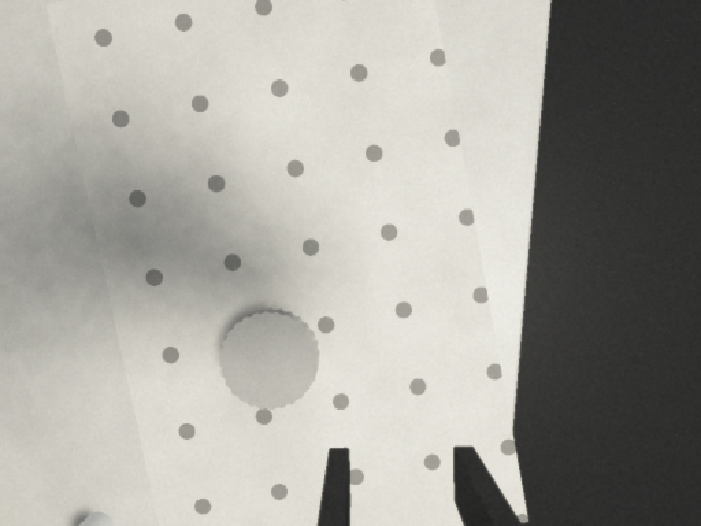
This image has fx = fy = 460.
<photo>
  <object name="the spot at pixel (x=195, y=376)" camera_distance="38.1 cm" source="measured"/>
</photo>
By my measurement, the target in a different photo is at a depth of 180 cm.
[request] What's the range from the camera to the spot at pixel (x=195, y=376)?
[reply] 38.1 cm
